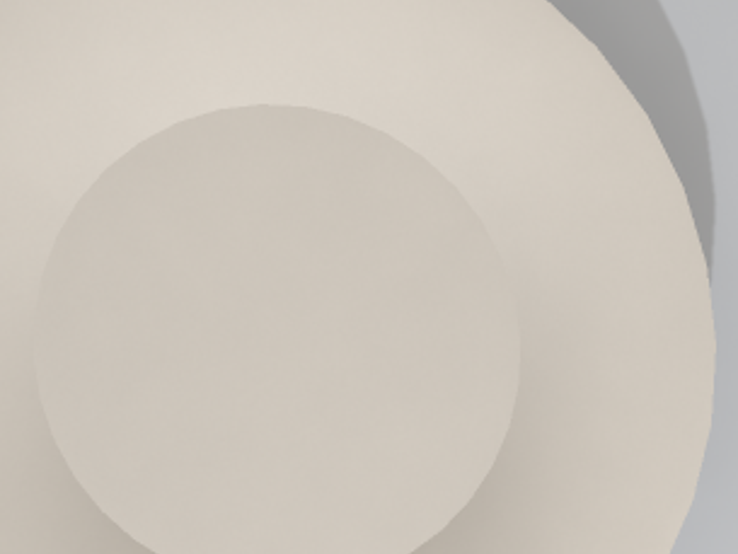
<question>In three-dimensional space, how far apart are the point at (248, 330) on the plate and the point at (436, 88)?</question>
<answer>About 5.6 centimeters.</answer>
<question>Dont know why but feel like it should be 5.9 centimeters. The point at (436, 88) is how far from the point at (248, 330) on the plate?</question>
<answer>Looks like 5.6 centimeters.</answer>
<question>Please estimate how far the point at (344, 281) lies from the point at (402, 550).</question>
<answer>That's roughly 5.1 centimeters.</answer>
